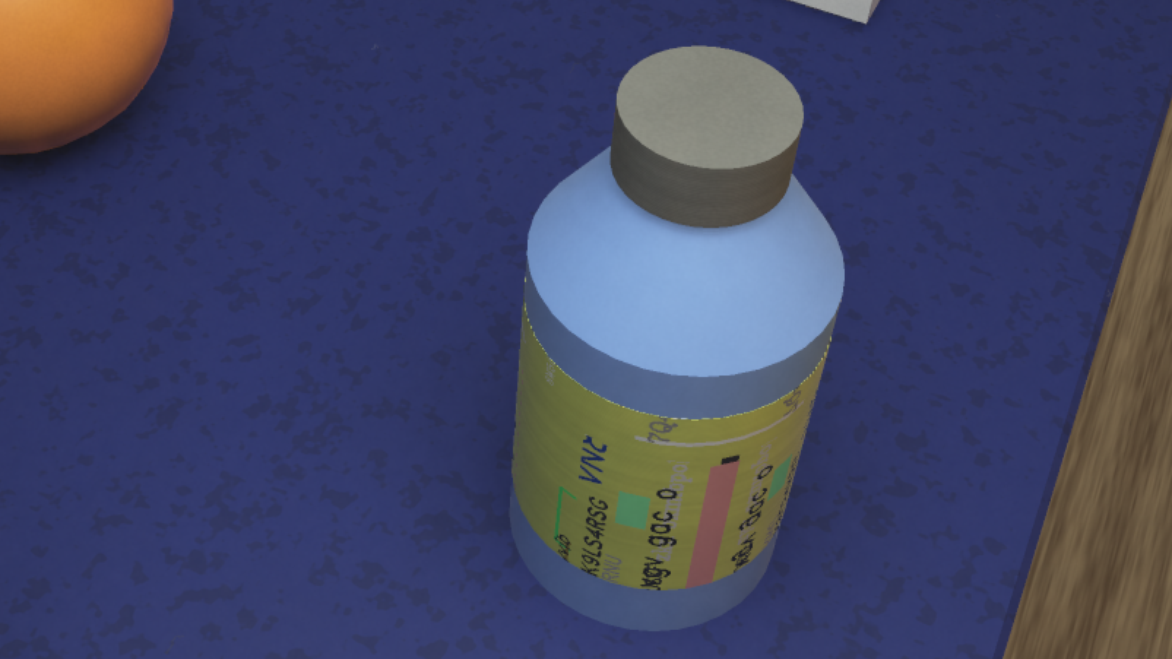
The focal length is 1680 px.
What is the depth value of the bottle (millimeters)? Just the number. 275
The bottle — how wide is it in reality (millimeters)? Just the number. 53
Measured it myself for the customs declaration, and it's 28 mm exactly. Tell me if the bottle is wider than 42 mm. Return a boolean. False
